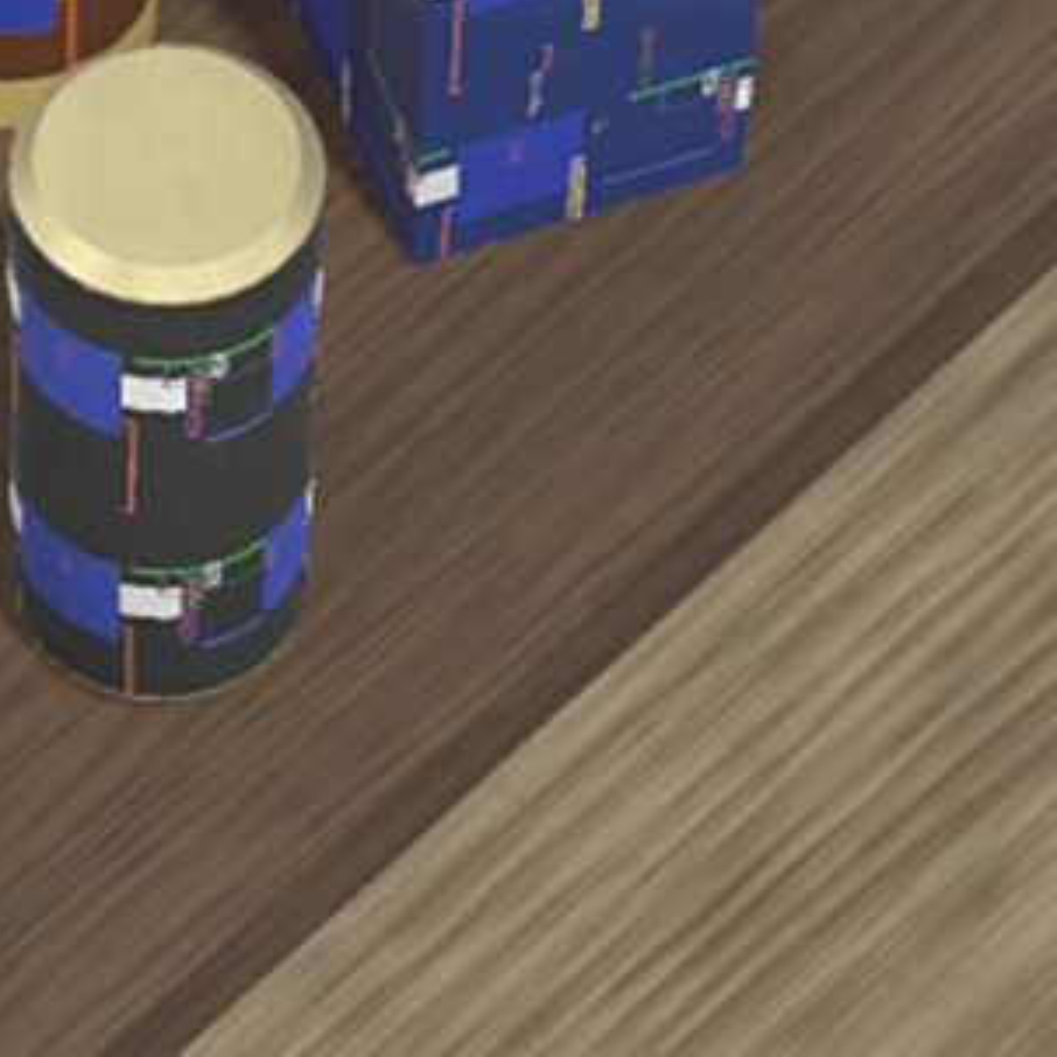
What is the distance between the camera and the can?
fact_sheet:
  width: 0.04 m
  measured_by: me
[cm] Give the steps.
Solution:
Physical span ≈ 4.0 cm (as stated)
Endpoints: (12, 371), (316, 371)
Span in the image = 316 - 12 = 304 px
Focal length ≈ 9780 px
Depth = focal length · physical span / span in the image = 9780 · 4.0 / 304 = 128.7 cm
